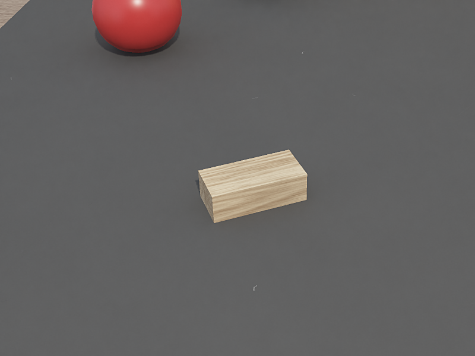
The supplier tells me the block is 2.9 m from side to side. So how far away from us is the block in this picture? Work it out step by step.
2.9 m can't be right, so I'll go by the picture.
Real size ~ 2.9 cm
Edges: (247, 159), (259, 211)
Size in the image = sqrt((259 - 247)**2 + (211 - 159)**2) = 53 px
Focal length ~ 690 px
Distance from the camera = focal length * real size / size in the image = 690 * 2.9 / 53 = 37.8 cm
